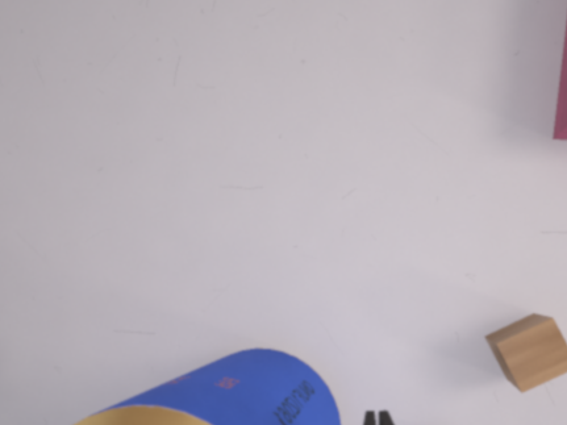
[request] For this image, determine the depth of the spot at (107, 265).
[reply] It's 24.2 cm away.
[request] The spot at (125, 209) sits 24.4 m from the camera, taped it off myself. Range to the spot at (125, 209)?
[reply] That 24.4 m doesn't fit this picture. I'd estimate 24.4 cm.
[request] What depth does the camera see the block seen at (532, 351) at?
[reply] The camera is 16.6 cm from the block seen at (532, 351).
